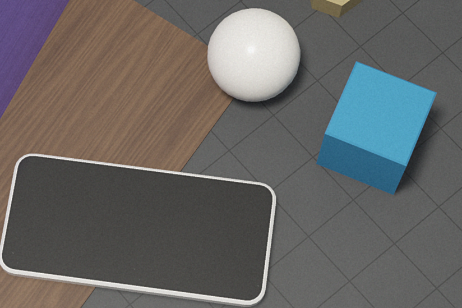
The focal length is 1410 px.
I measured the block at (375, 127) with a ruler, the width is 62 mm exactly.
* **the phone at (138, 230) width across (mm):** 96
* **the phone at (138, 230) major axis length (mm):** 198
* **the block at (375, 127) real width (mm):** 62
